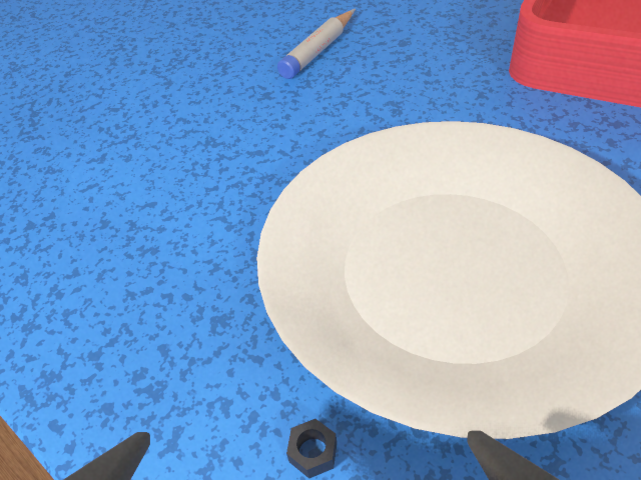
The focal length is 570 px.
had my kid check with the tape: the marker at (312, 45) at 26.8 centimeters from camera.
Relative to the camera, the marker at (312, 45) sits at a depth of 26.8 centimeters.
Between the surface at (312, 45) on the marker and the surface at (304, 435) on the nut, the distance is 18.8 centimeters.
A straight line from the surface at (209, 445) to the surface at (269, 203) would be 9.2 centimeters long.
